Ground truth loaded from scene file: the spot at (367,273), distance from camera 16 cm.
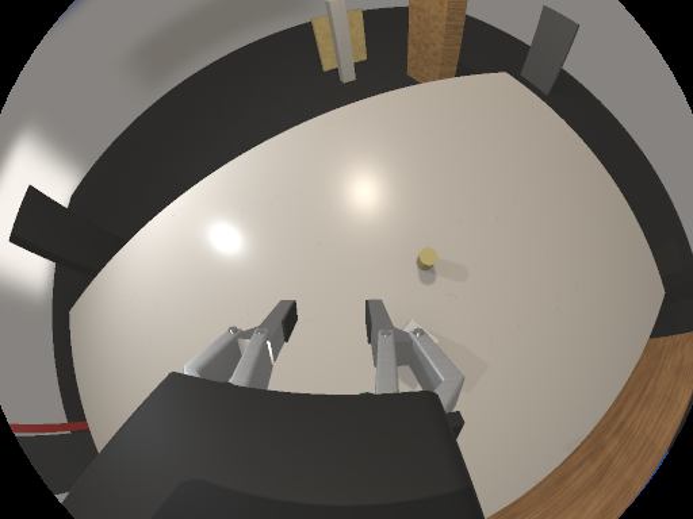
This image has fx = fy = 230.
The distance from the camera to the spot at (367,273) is 16 cm.
